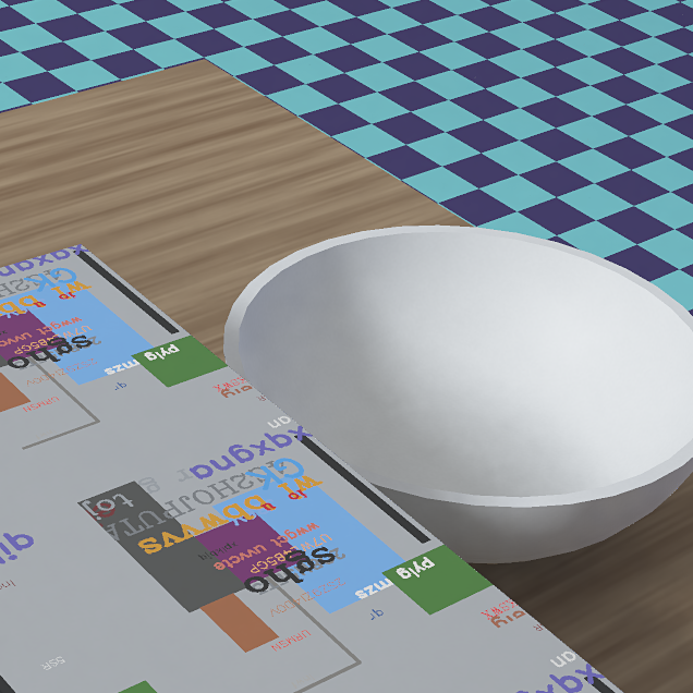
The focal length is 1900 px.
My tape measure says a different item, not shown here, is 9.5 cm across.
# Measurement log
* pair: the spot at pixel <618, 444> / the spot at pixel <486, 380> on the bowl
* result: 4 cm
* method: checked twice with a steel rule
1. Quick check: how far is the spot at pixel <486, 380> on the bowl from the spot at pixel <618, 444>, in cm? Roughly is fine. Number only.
4
